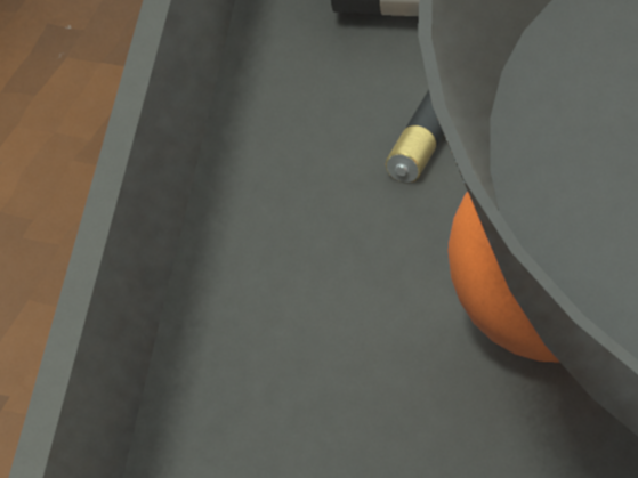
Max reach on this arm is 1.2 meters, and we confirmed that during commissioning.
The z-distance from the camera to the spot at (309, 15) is 0.878 meters.
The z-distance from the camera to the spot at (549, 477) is 0.709 meters.
